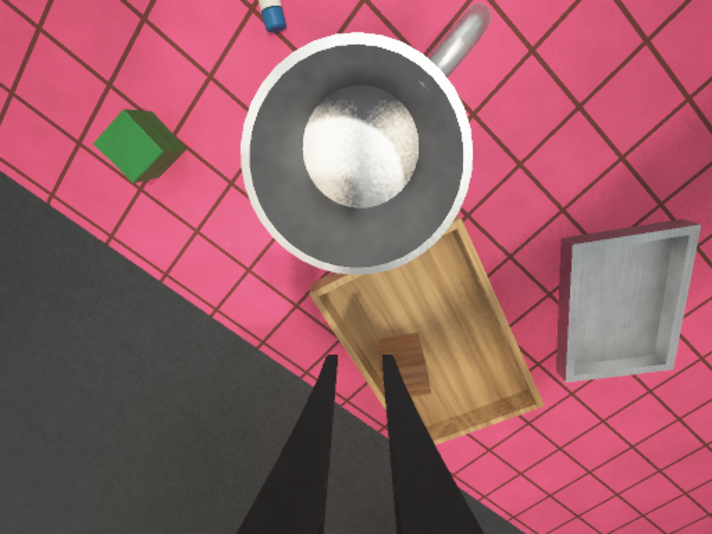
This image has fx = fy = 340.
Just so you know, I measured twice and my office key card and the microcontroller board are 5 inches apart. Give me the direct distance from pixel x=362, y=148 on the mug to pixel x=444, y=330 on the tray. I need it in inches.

about 6 inches

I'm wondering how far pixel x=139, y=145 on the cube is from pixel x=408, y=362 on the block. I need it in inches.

about 9 inches

